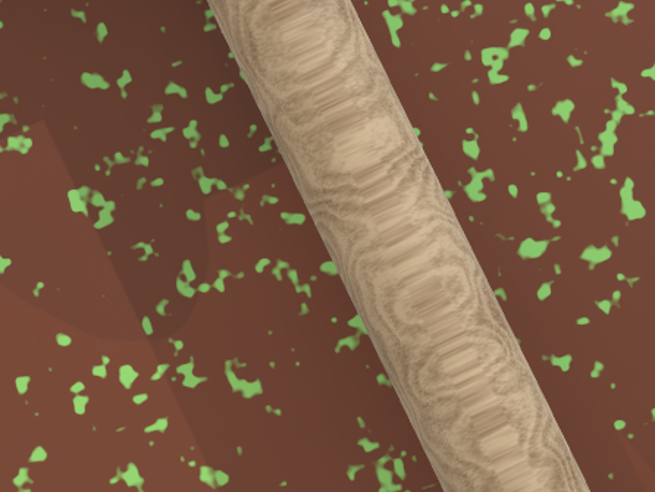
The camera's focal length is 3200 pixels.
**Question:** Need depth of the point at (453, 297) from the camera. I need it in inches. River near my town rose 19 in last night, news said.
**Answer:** 23.5 in

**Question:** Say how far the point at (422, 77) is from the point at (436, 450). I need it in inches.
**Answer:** 3.1 in

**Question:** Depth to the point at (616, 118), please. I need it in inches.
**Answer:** 24.7 in

